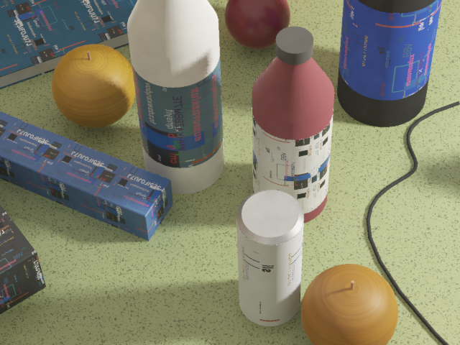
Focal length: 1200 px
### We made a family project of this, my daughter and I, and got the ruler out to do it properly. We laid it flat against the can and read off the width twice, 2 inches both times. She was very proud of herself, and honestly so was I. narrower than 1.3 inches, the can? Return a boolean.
False

